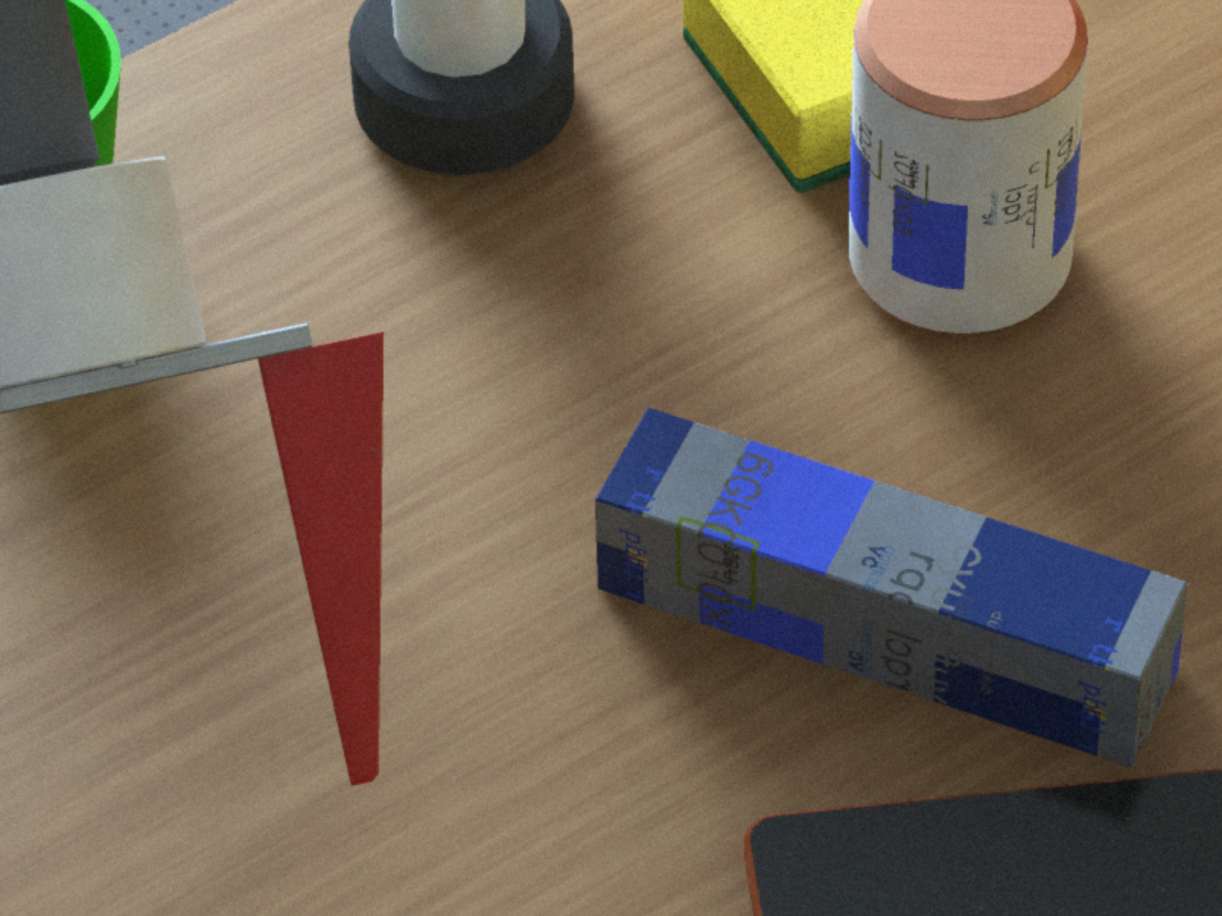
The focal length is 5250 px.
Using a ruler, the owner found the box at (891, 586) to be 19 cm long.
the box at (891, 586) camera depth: 164 cm
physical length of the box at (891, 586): 19 cm
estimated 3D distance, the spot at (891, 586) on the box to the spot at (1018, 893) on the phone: 11 cm
